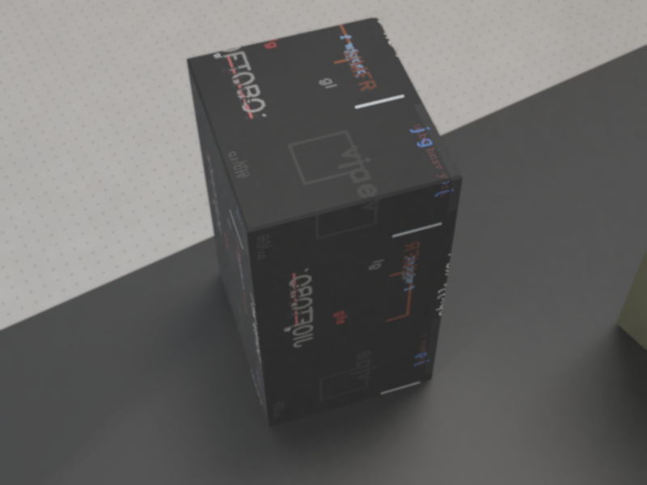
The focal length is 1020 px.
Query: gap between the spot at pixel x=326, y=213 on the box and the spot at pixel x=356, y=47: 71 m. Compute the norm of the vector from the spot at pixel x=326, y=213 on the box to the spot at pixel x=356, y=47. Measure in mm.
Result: That 71 m doesn't fit this picture. I'd estimate 71 millimeters.
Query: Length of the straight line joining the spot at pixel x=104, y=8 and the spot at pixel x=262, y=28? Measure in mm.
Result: approx. 308 millimeters
